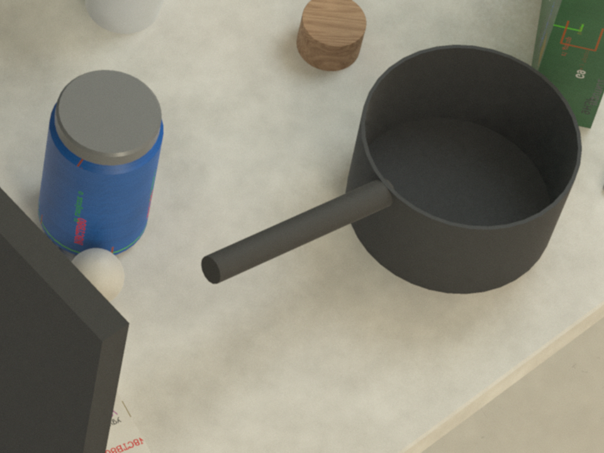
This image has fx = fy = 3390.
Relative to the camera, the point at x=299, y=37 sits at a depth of 269 centimetres.
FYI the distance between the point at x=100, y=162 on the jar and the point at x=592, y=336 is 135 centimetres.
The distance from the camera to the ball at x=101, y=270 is 252 centimetres.
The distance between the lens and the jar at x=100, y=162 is 246 centimetres.
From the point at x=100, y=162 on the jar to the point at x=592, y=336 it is 135 centimetres.
